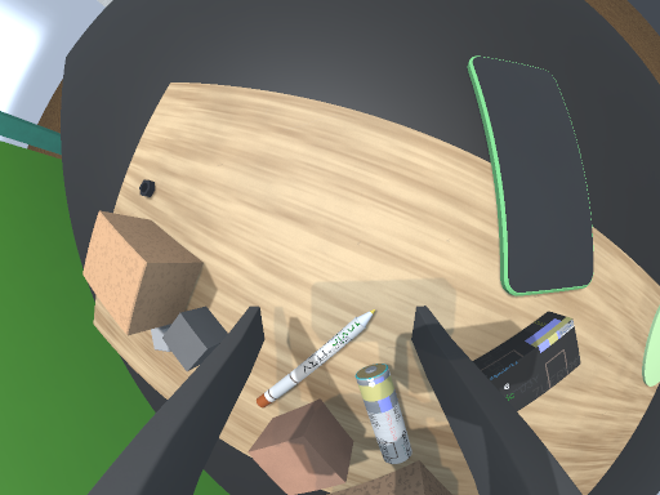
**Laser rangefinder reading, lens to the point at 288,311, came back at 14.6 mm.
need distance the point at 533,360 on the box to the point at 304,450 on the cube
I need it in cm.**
12.3 cm

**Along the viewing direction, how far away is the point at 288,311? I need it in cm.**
14.6 mm can't be right. It looks like about 14.6 cm.

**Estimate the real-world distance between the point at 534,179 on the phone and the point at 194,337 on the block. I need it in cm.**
21.6 cm

